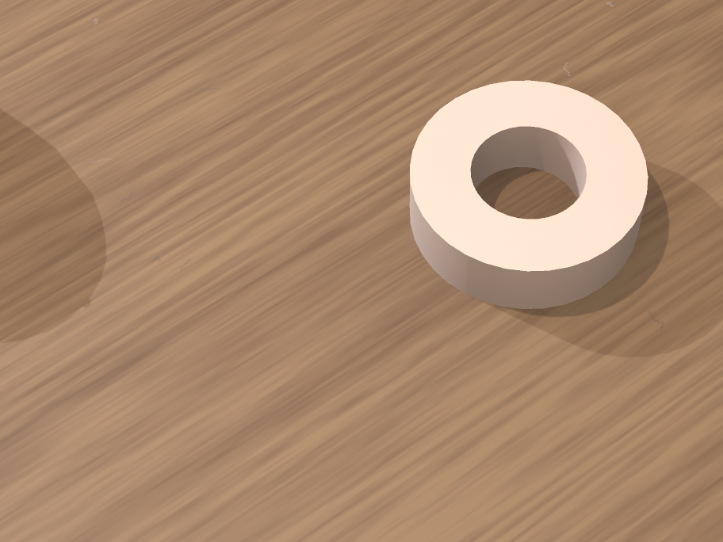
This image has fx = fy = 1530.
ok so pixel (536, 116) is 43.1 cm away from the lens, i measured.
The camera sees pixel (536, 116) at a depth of 43.1 cm.
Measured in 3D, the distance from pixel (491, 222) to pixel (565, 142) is 3.6 cm.
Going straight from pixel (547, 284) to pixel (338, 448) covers 7.1 cm.
